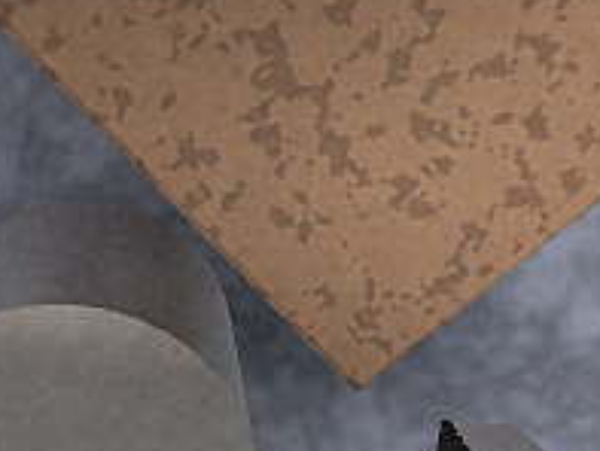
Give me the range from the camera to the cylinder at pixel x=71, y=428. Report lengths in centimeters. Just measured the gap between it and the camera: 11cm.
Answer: 11 centimeters
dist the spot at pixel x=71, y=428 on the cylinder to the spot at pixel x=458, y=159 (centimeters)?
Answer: 5.2 centimeters
